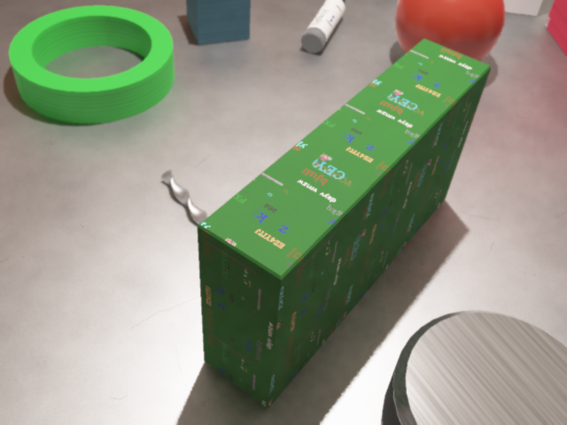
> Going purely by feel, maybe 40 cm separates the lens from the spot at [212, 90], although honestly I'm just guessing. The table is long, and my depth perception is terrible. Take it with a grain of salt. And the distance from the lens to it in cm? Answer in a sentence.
Its depth is about 43 cm.
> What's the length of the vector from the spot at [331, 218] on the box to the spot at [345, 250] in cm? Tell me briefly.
Looks like 3 cm.
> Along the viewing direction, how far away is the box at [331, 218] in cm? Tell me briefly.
Close to 23 cm.
